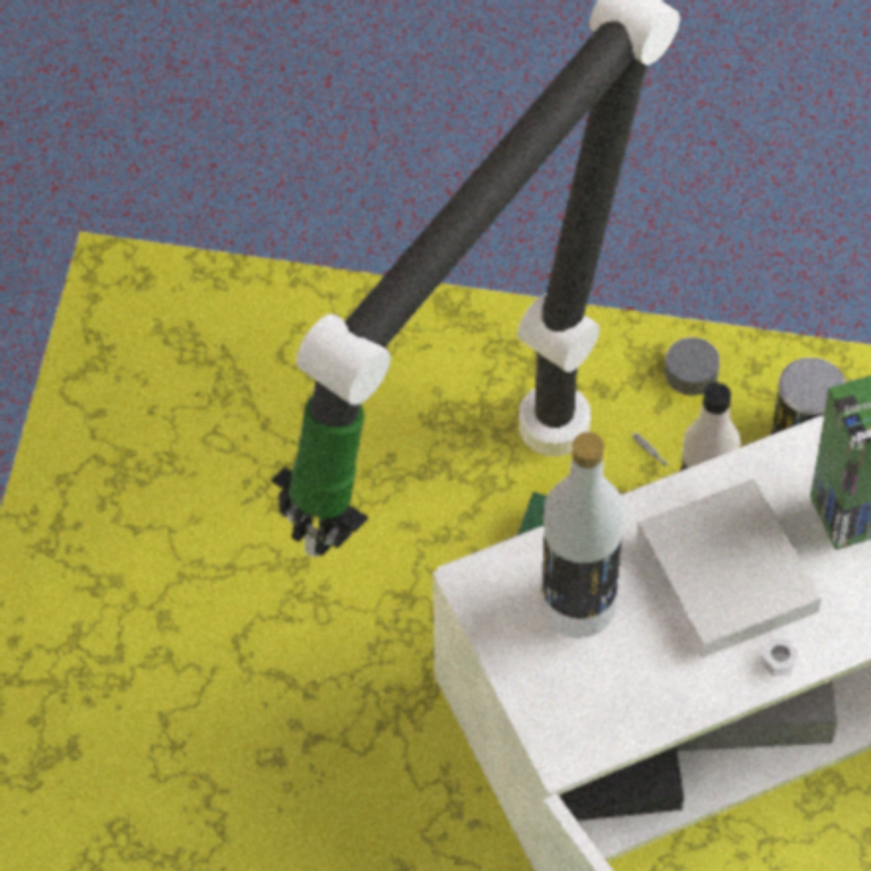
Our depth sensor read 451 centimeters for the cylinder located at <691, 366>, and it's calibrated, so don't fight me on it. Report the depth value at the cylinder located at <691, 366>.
451 centimeters.
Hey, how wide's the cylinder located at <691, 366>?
Around 7 centimeters.
